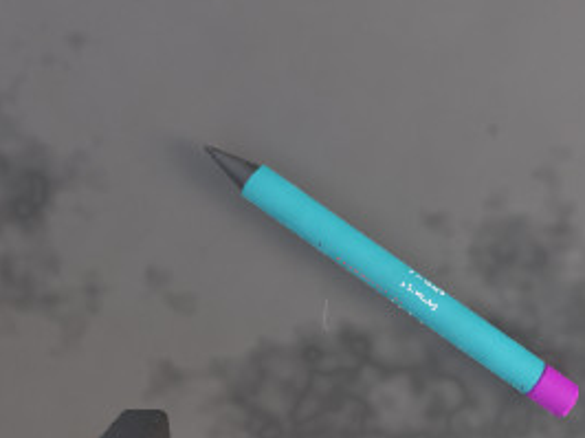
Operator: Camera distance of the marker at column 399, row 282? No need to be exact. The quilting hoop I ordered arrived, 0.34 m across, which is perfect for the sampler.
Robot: About 0.22 m.
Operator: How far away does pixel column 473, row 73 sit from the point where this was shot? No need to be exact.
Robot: Looks like 0.22 m.
